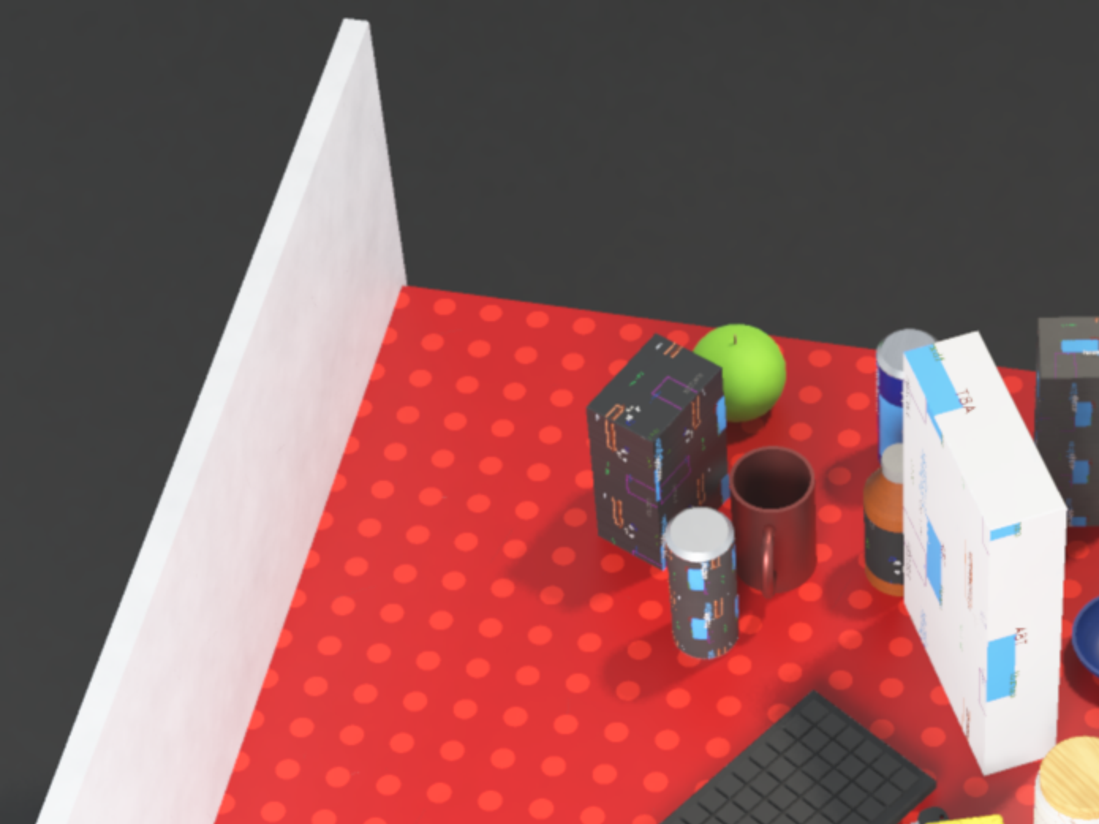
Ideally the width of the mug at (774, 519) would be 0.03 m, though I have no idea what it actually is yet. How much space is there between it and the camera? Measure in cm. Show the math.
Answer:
True size ≈ 6.5 cm
Edge pixels: (733, 524), (815, 519)
Size in the image = √((815 − 733)² + (524 − 519)²) = 82 px
Focal length ≈ 4090 px
Distance from the camera = focal length × true size ÷ size in the image = 4090 × 6.5 ÷ 82 = 324.2 cm
